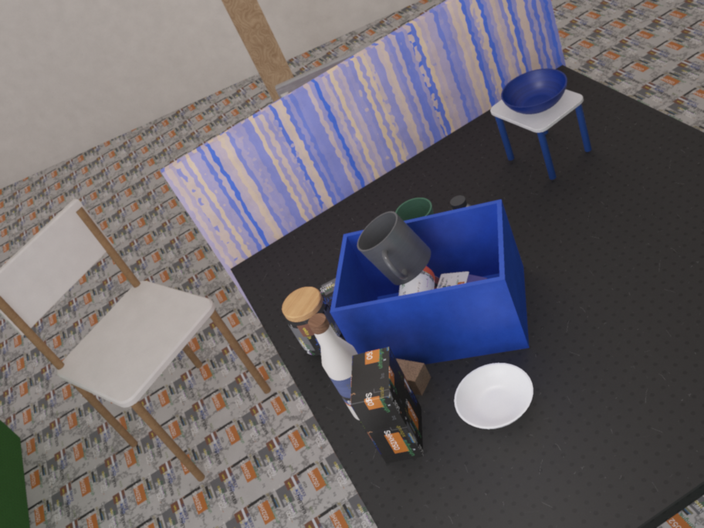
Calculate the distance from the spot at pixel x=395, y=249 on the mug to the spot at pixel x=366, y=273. Roughly 7.7 inches
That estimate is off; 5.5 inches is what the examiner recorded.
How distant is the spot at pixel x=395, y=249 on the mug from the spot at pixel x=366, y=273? 5.5 inches
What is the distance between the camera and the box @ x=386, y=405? Roughly 33.6 inches
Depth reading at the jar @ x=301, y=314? Roughly 41.2 inches
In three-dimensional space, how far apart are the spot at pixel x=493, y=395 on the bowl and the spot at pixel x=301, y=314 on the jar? Roughly 10.8 inches
